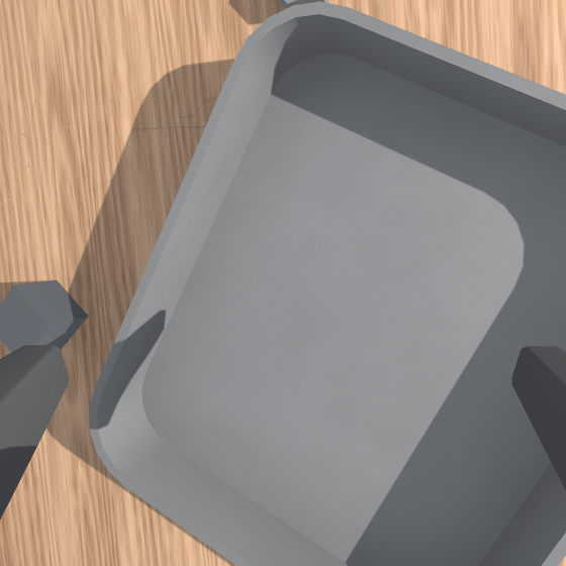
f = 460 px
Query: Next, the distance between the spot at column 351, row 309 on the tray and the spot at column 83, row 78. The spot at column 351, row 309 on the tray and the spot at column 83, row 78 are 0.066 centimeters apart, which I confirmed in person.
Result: 0.066 centimeters can't be right. It looks like about 18.4 centimeters.
